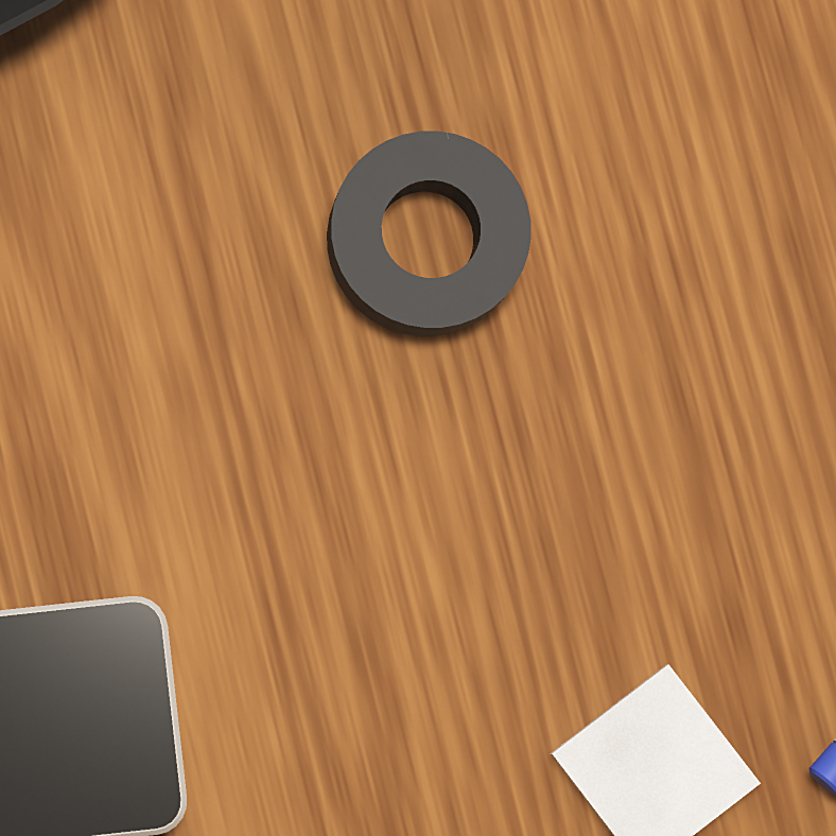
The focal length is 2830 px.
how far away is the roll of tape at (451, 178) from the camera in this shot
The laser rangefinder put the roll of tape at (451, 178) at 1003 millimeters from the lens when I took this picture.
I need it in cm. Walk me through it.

Depth ~ 100.3 cm (your figure)
No estimate is needed, so the answer is 100.3 cm.
